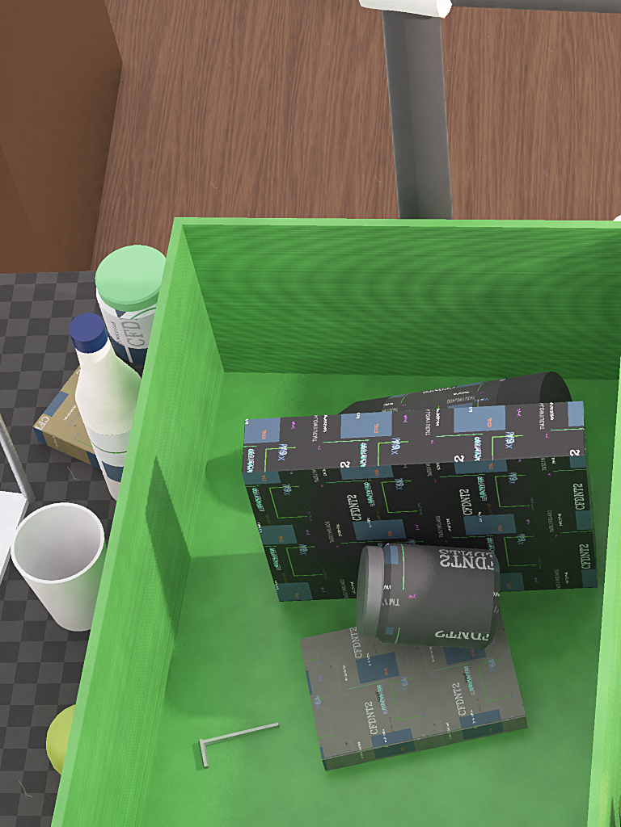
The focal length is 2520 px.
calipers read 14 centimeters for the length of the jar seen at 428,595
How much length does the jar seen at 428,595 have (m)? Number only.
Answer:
0.14
